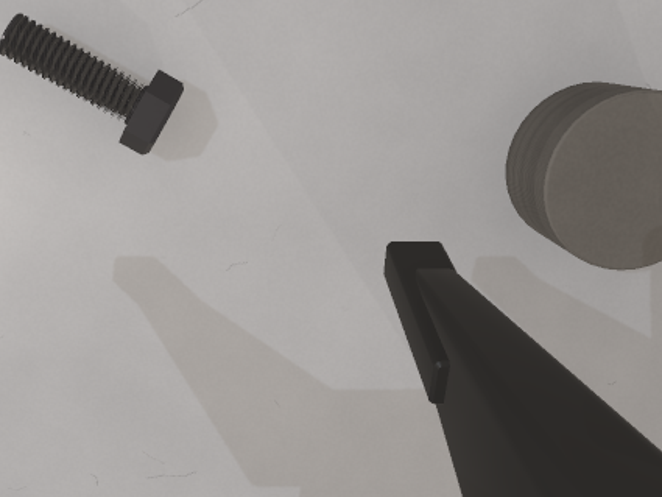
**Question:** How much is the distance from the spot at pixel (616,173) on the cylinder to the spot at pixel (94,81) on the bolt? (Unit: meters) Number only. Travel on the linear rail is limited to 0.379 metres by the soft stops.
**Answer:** 0.109

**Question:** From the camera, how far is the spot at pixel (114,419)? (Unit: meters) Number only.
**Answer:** 0.177

